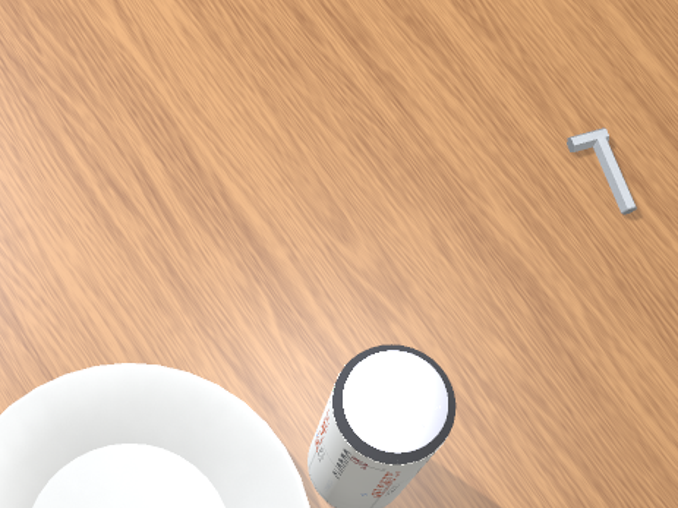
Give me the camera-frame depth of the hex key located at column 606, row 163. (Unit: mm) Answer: 716 millimetres
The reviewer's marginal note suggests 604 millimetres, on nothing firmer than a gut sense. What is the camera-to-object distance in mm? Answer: 716 millimetres
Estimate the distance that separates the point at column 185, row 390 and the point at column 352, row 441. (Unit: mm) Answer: 148 millimetres
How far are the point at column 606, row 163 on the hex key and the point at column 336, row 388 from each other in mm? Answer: 269 millimetres
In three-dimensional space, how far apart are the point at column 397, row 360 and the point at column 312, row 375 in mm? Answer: 140 millimetres
